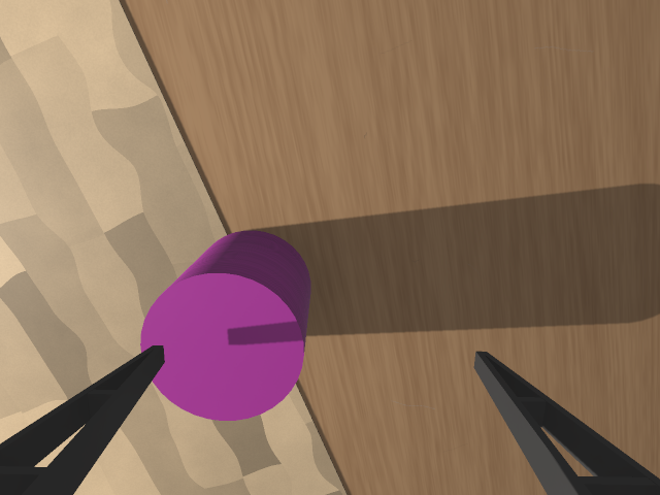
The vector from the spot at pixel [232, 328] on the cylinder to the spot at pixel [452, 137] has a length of 13 centimeters.
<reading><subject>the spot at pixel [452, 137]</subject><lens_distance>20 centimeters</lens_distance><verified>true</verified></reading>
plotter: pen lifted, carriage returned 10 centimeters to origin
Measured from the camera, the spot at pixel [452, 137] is 20 centimeters away.
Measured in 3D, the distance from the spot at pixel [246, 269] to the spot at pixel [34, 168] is 13 centimeters.
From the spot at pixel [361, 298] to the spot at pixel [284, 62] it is 12 centimeters.
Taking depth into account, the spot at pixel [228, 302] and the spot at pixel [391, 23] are 14 centimeters apart.
